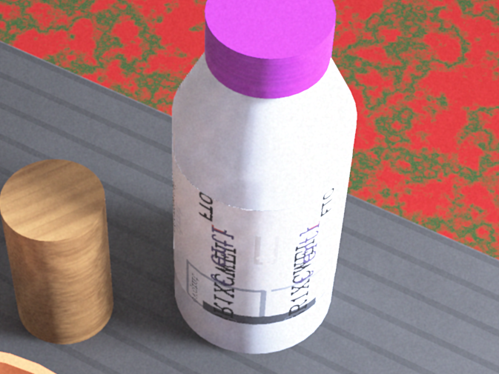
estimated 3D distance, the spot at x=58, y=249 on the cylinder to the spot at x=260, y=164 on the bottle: 6.2 cm
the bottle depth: 32.2 cm
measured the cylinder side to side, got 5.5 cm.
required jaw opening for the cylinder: 5.5 cm
